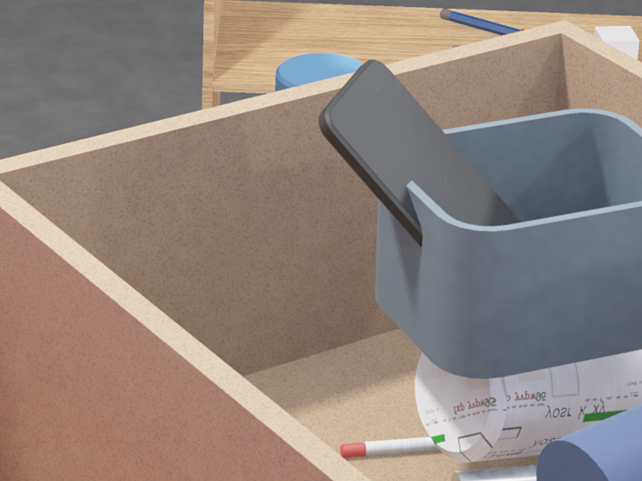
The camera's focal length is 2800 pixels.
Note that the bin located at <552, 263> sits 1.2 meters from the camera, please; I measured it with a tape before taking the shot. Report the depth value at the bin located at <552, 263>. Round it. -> It's 1.2 meters, as stated.
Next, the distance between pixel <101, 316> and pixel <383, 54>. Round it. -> It comes to 1.1 meters.
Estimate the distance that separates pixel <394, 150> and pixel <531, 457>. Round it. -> I get 0.2 meters.
